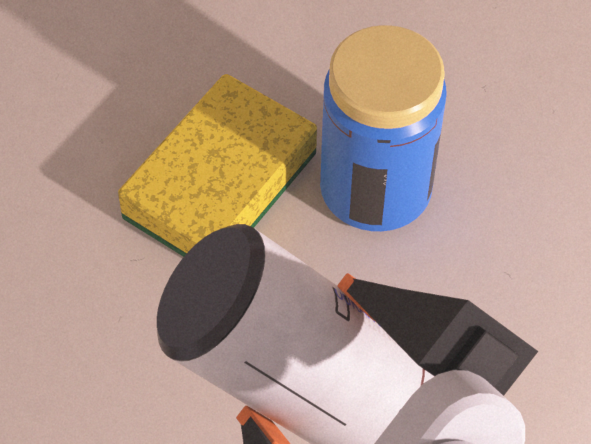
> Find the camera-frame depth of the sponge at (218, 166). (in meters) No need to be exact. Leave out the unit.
0.94
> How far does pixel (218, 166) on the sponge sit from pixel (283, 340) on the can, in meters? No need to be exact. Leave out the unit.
0.3
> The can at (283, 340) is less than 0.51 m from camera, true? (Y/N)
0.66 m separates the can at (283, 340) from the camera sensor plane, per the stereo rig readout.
N
